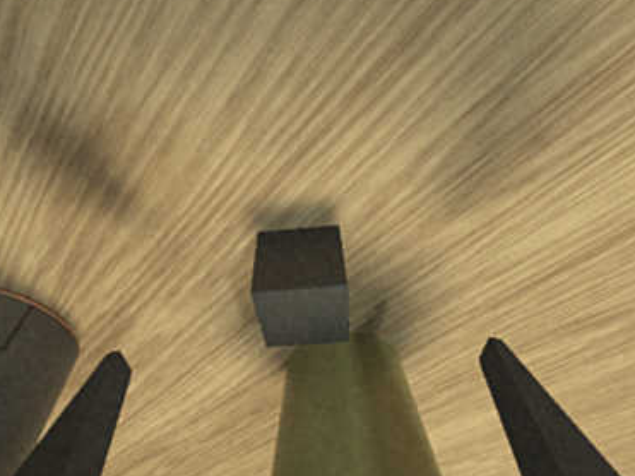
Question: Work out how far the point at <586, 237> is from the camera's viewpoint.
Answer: 14.6 cm.

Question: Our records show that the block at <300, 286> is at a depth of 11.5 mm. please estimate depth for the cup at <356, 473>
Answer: 12.7 cm.

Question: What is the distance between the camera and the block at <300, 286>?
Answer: It looks closer to 11.5 cm, so I'd double-check that 11.5 mm.

